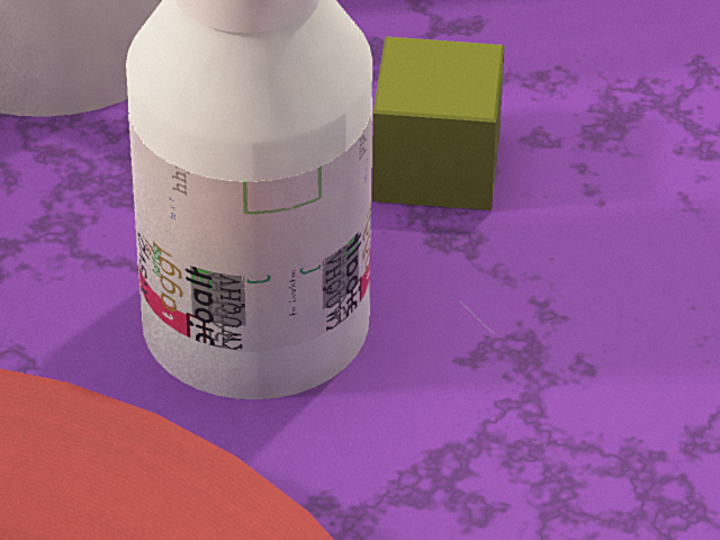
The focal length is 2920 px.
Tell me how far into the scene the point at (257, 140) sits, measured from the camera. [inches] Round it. 23
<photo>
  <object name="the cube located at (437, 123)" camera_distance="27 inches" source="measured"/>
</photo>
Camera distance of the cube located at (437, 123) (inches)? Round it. 27
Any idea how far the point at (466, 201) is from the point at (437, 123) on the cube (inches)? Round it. 1
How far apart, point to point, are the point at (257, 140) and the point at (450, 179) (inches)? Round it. 4
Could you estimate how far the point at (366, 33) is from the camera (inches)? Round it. 30
